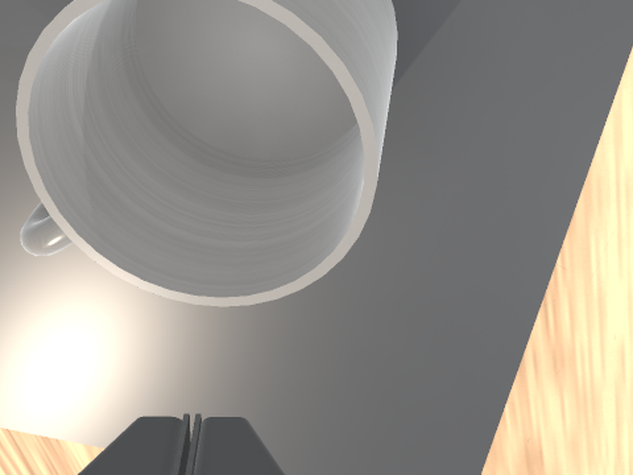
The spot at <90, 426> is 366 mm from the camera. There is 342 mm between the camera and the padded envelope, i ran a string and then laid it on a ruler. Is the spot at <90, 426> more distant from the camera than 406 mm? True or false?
false
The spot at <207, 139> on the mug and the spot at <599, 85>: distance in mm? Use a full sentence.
From the spot at <207, 139> on the mug to the spot at <599, 85> it is 127 mm.
